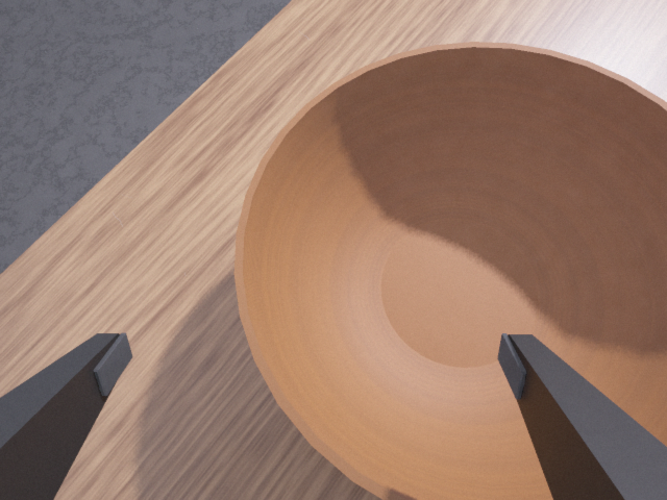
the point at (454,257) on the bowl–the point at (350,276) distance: 2 inches
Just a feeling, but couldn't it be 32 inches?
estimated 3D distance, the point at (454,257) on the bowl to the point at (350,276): 2 inches
